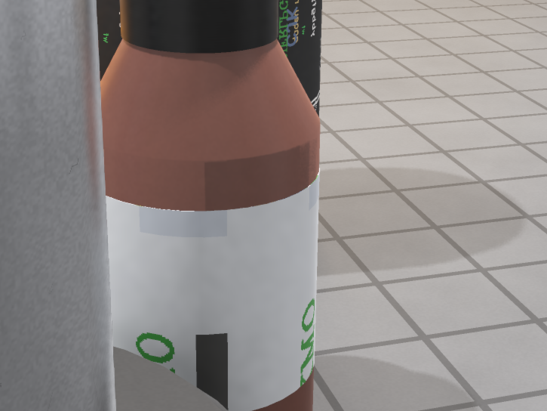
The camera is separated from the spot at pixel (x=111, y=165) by 21.2 cm.
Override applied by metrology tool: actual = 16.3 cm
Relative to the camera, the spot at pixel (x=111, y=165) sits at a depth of 16.3 cm.
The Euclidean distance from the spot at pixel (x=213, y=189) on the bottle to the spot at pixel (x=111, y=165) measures 1.5 cm.
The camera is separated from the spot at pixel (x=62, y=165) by 10.4 cm.
